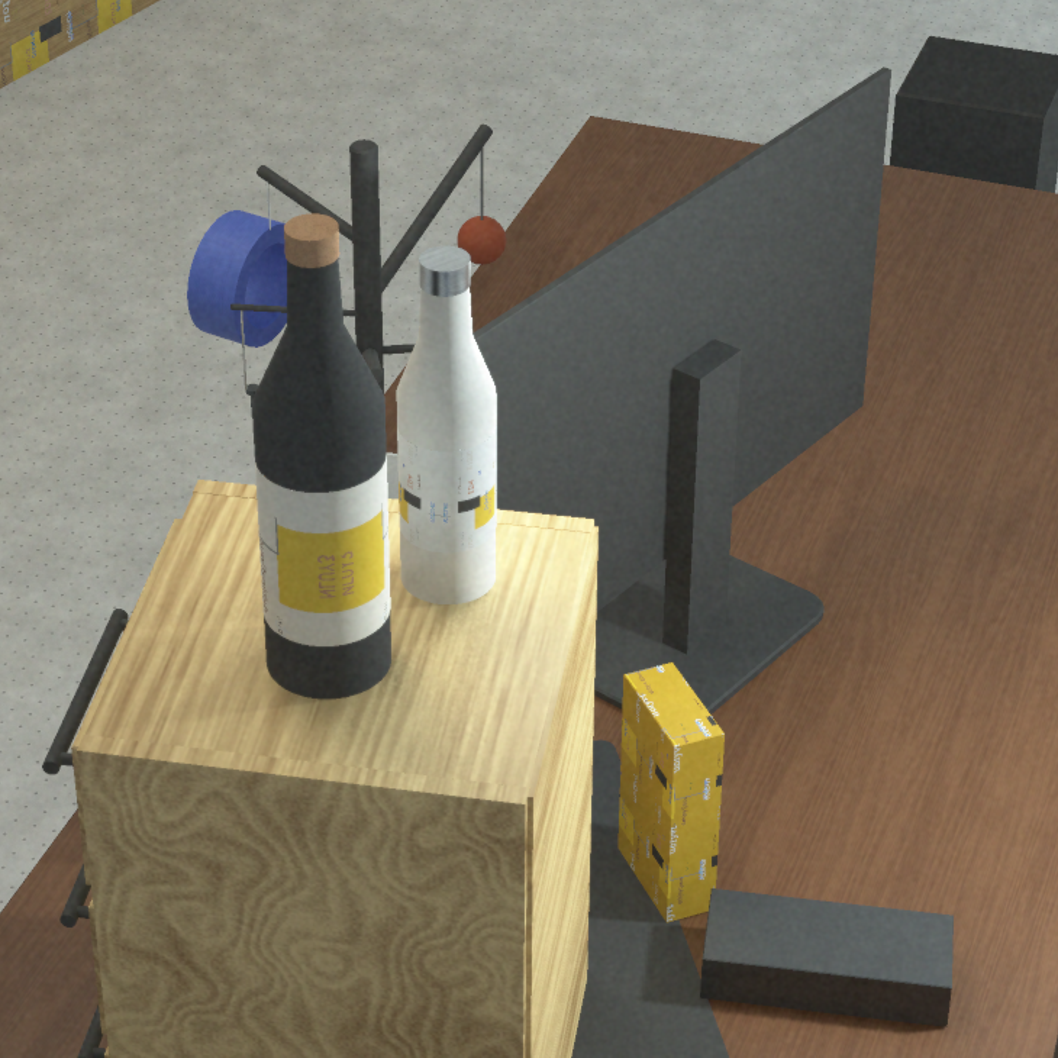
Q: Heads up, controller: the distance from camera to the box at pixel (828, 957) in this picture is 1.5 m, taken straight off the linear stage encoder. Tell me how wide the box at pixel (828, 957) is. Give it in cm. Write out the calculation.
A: Depth ≈ 150.0 cm (given)
Edges: (822, 1012), (835, 901)
Apparent span = √((835 − 822)² + (1012 − 901)²) = 112 px
Focal length ≈ 2830 px
Actual span = depth × apparent span ÷ focal length = 150.0 × 112 ÷ 2830 = 5.9 cm
